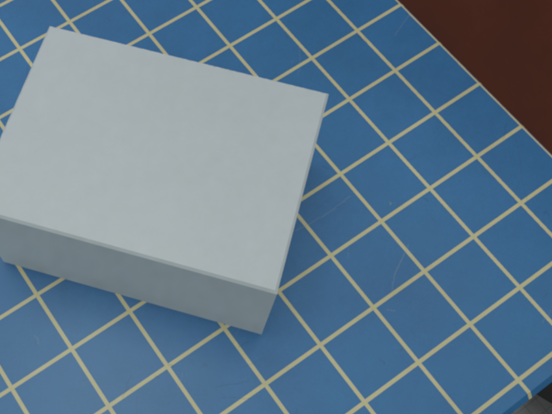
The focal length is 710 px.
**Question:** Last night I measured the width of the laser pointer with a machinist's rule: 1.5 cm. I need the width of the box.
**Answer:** 9 cm

